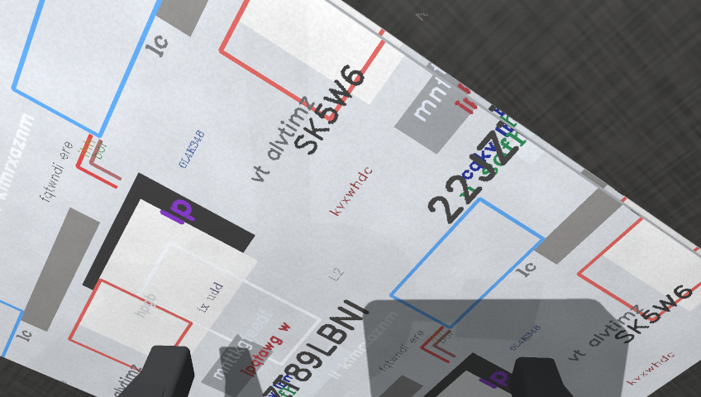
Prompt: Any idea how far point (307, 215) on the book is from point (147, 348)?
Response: approx. 79 mm

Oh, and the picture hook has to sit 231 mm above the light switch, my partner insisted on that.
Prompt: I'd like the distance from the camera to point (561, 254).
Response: approx. 152 mm

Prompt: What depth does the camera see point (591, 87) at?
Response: approx. 140 mm

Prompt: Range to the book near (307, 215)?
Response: approx. 150 mm

